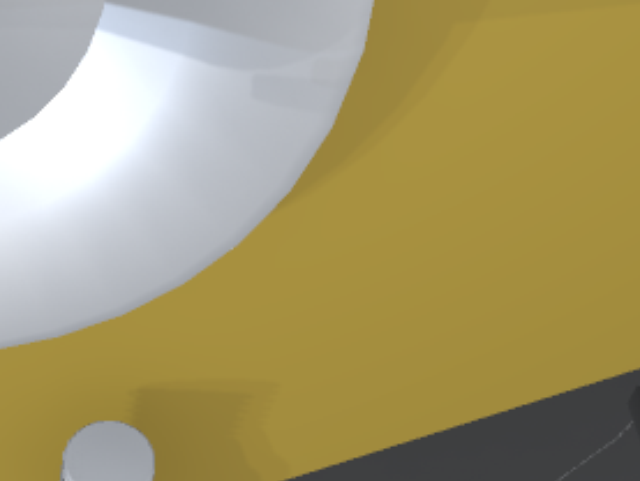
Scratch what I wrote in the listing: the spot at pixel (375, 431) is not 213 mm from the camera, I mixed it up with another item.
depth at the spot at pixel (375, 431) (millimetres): 288
